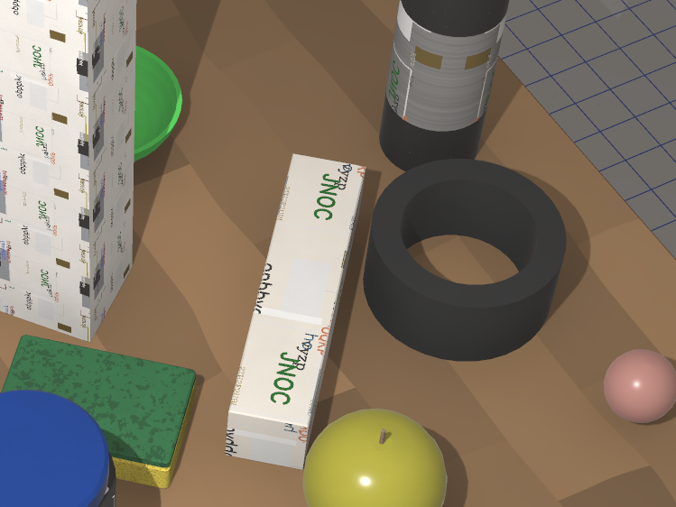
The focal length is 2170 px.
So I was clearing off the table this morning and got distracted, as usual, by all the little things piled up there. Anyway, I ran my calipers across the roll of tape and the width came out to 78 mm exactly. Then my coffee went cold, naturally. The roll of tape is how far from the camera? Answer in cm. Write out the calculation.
Real span ≈ 7.8 cm (given)
Edges: (368, 245), (558, 274)
Apparent span = sqrt((558 - 368)^2 + (274 - 245)^2) = 192 px
Depth = focal length * real span / apparent span = 2170 * 7.8 / 192 = 88.2 cm
